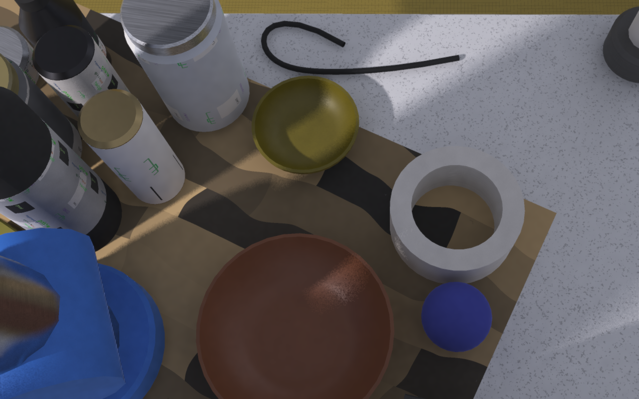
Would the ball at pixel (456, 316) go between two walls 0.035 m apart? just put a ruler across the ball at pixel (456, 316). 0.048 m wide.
No
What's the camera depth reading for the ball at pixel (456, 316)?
0.473 m
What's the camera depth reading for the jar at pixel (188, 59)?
0.489 m
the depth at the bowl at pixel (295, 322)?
0.527 m
